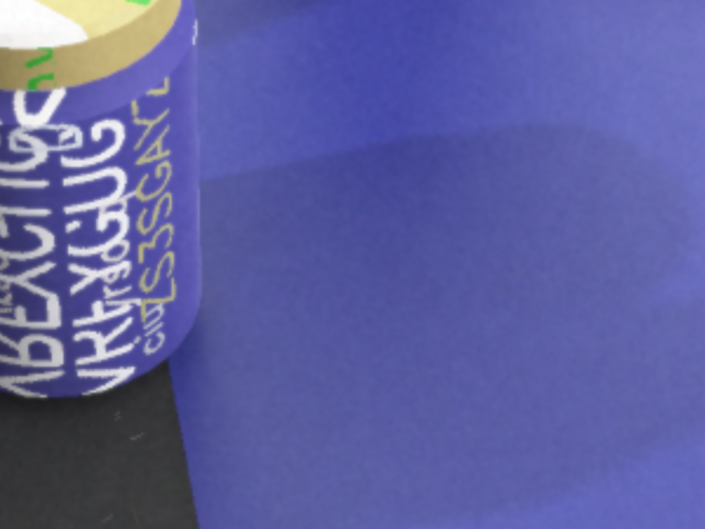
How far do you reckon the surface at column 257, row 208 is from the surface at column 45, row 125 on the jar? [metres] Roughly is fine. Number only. 0.12
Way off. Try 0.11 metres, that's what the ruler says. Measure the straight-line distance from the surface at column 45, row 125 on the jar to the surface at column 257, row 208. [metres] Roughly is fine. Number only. 0.11
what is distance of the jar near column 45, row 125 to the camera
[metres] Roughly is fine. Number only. 0.49
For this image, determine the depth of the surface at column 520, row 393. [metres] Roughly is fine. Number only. 0.55
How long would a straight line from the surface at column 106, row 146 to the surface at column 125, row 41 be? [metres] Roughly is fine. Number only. 0.02
